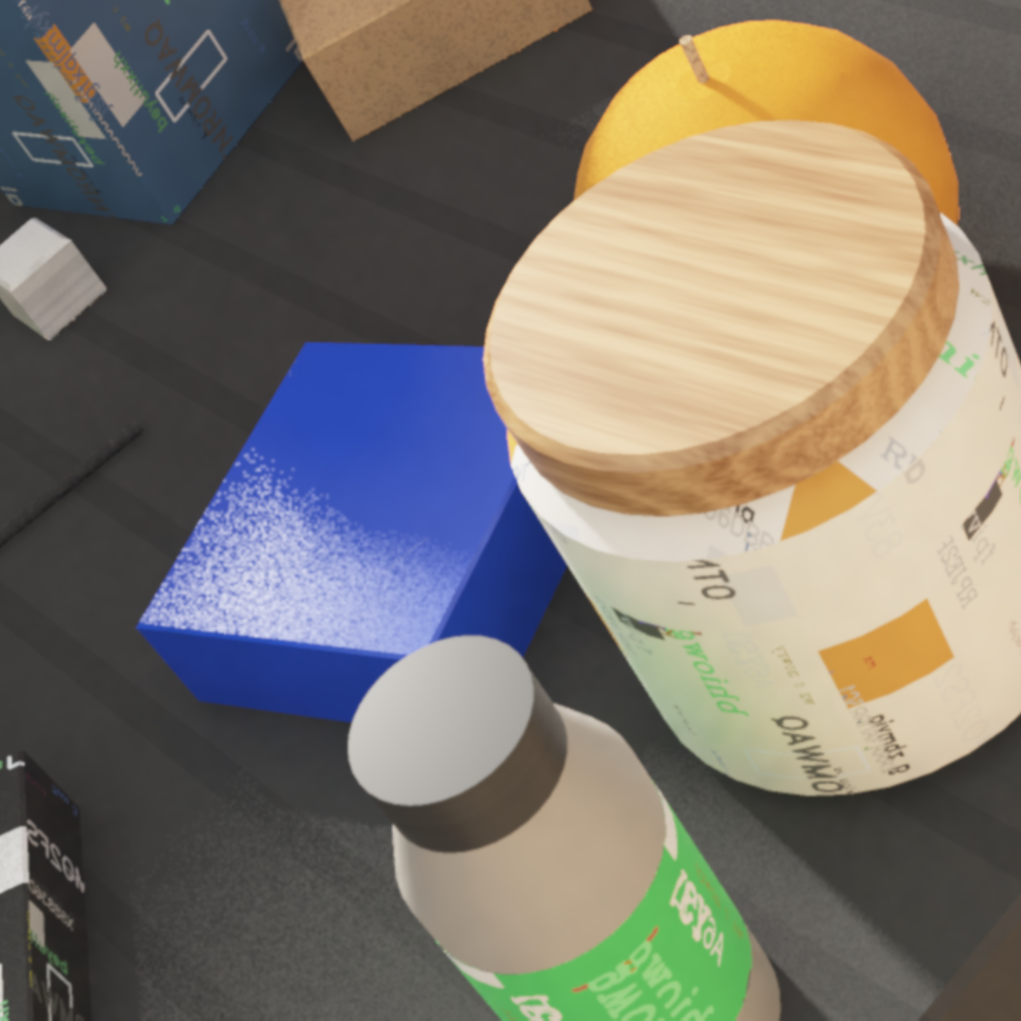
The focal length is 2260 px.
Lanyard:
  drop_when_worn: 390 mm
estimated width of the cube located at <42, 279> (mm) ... 24
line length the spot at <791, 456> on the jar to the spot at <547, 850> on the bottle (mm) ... 71
